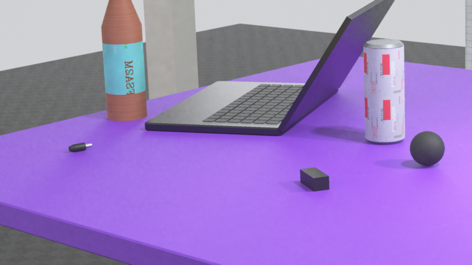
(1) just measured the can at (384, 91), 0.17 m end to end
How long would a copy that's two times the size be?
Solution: That comes to 0.34 m.
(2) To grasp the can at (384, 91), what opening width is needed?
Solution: 0.06 m wide.
